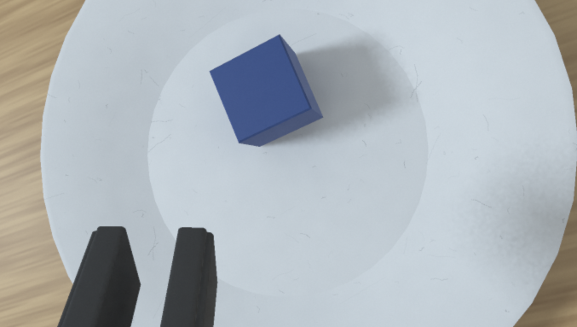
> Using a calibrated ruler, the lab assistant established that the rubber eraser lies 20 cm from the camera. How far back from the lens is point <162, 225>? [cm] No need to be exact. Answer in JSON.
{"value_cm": 23}
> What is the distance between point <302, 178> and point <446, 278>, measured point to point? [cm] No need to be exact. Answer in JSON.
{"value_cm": 8}
